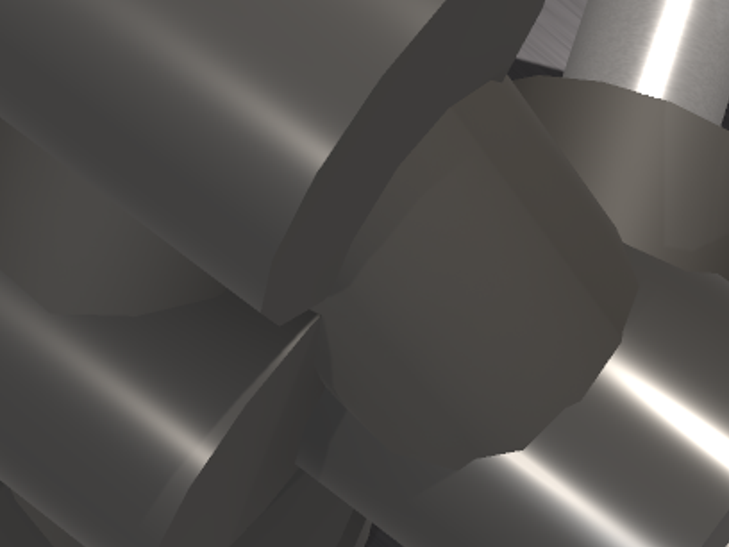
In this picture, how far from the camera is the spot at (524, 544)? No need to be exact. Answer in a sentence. Measured from the camera, the spot at (524, 544) is 68 cm away.
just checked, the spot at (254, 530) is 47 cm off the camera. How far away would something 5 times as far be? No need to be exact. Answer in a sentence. It works out to 235 cm.
